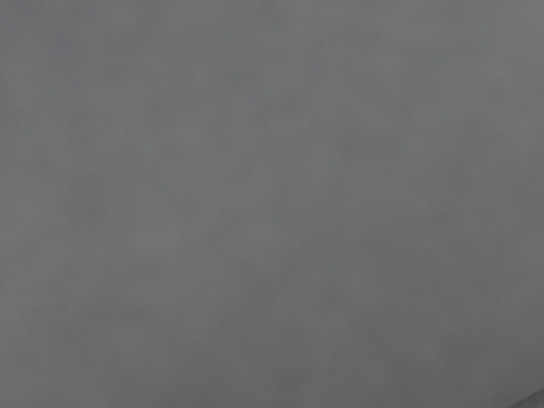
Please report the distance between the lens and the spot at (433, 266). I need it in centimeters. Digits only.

43.1

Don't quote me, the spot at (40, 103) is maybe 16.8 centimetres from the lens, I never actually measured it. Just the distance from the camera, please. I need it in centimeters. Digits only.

33

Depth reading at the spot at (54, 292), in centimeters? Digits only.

35.8

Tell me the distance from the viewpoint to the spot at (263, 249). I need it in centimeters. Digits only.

39

